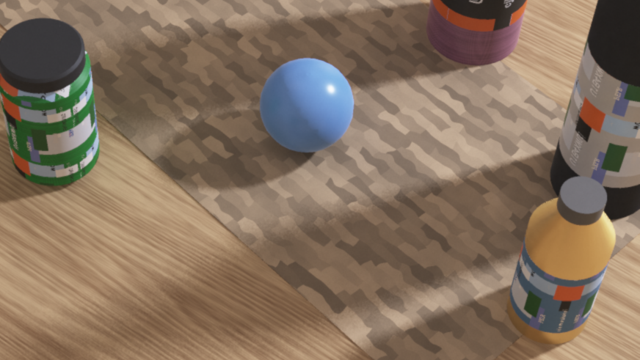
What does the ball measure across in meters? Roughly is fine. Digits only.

0.07

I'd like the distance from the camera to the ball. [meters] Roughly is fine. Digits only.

1.11

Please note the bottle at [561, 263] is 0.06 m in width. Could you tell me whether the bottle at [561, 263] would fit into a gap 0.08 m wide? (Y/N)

Y.

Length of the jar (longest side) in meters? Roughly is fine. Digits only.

0.14

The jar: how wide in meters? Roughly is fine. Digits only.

0.07

